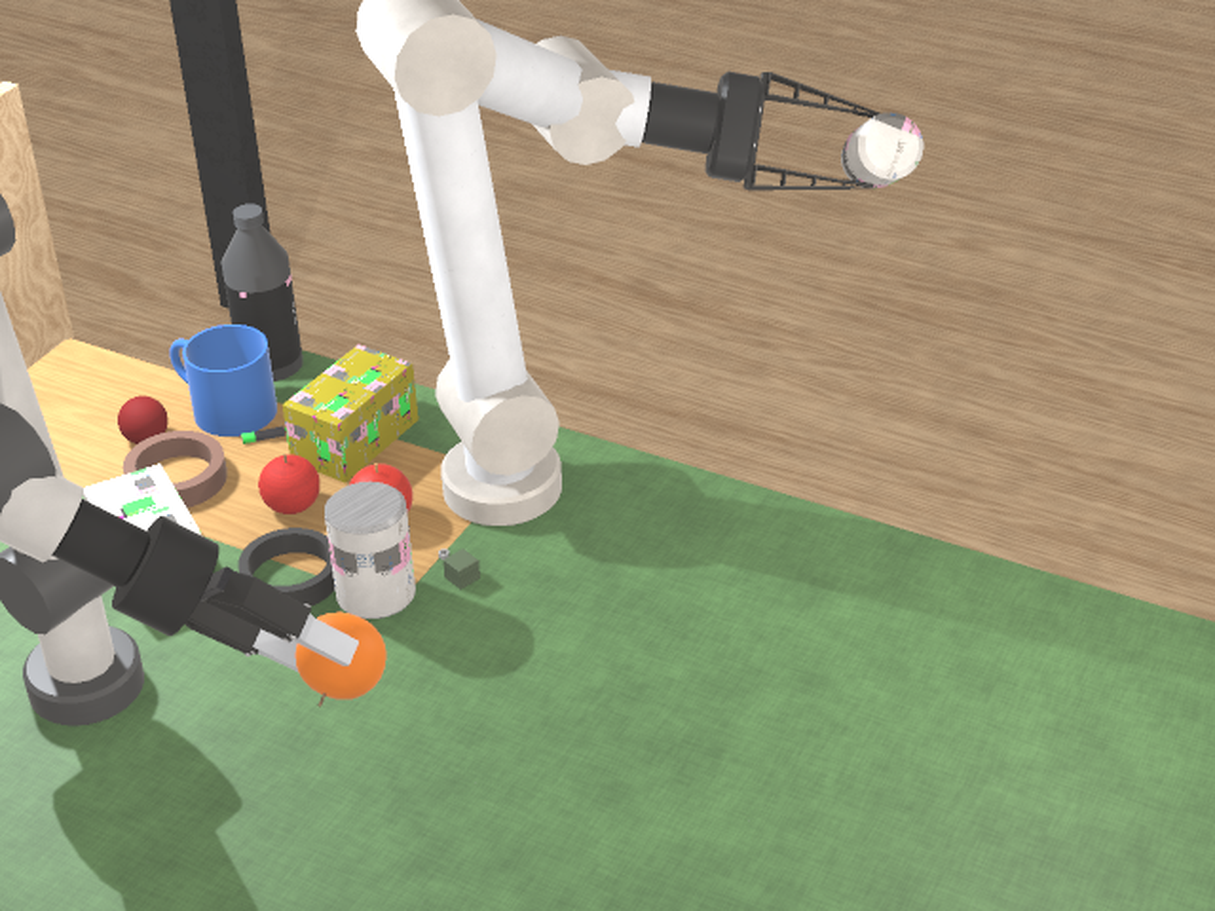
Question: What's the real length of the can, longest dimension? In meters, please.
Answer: ~0.13 meters

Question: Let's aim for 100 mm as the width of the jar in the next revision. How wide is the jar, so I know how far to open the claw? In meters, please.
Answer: ~0.06 meters

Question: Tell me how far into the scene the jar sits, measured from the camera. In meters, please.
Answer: ~1.96 meters

